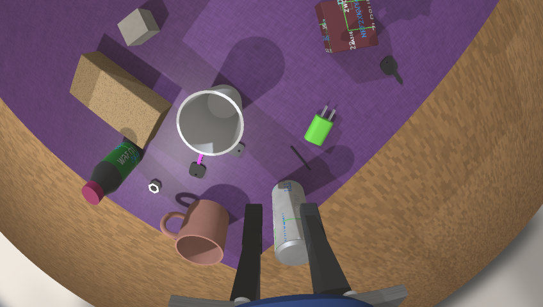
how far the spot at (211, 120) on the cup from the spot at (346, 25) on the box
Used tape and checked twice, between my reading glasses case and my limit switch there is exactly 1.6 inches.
8.3 inches.

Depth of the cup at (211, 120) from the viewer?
11.7 inches.

